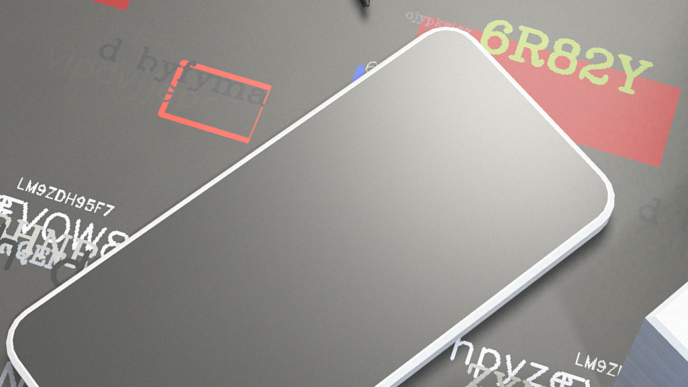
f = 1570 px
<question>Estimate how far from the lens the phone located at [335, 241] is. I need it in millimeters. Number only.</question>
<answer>424</answer>
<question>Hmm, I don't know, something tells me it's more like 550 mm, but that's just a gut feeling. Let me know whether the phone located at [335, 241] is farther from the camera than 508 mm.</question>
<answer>No.</answer>
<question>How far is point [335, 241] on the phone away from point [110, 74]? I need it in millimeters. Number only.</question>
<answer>87</answer>
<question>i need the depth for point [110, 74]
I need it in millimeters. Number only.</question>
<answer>455</answer>
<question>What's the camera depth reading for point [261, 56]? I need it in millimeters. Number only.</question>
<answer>458</answer>
